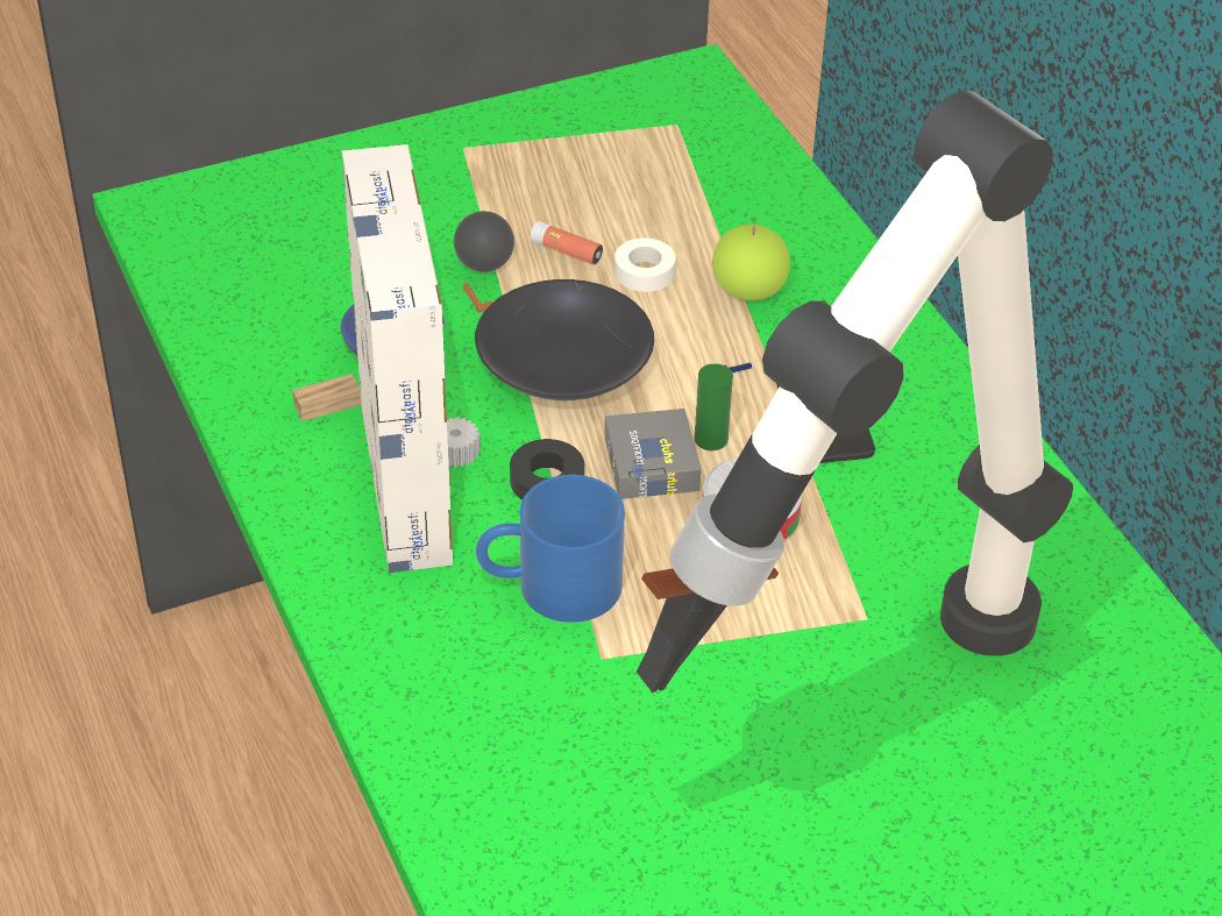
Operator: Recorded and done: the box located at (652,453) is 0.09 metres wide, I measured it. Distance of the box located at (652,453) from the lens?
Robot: 2.38 metres.
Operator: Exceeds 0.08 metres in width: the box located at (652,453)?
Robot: Yes.
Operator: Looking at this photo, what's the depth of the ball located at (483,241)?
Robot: 2.58 metres from the camera.
